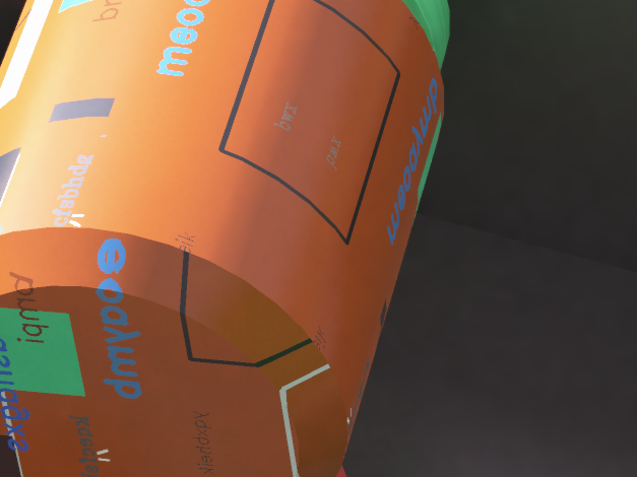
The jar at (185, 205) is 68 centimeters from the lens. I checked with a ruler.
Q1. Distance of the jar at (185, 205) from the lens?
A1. 68 centimeters

